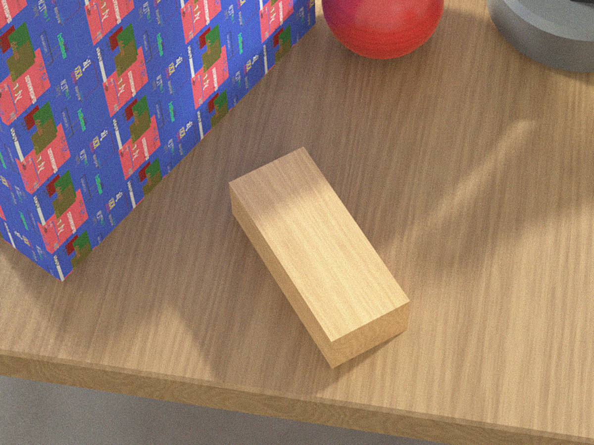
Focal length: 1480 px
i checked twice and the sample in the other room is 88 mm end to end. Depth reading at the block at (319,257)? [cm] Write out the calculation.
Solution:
Actual size ≈ 10.7 cm
Edges: (263, 166), (377, 344)
Size in the image = √((377 - 263)² + (344 - 166)²) = 211 px
Distance from the camera = focal length × actual size / size in the image = 1480 × 10.7 / 211 = 75.1 cm
